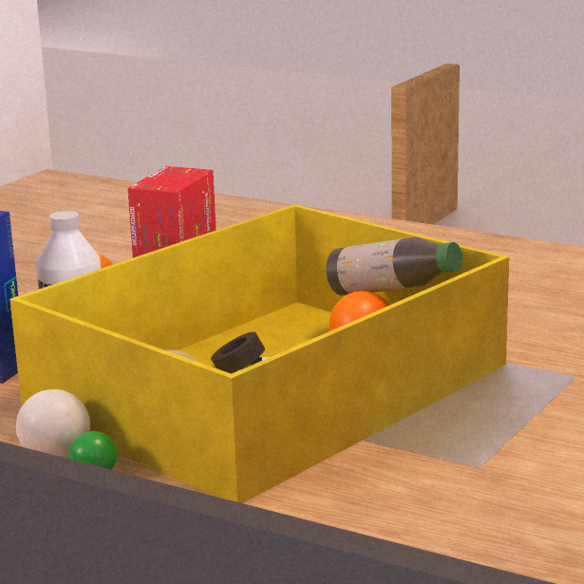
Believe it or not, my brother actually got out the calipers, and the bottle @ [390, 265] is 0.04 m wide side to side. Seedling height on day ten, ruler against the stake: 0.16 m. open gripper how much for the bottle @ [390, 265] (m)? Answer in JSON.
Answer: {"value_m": 0.04}
